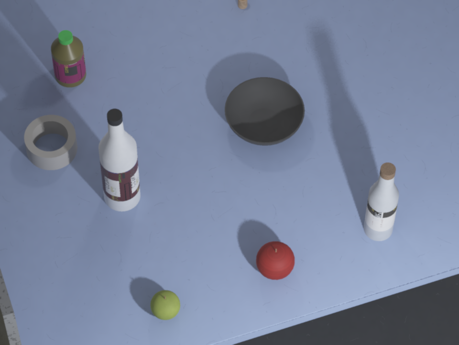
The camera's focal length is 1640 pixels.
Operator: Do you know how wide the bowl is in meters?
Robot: I'd estimate 0.17m.
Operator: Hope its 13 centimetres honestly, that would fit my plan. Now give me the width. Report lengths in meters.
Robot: It measures about 0.17m.
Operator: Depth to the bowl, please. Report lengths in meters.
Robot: About 3.52m from the camera.
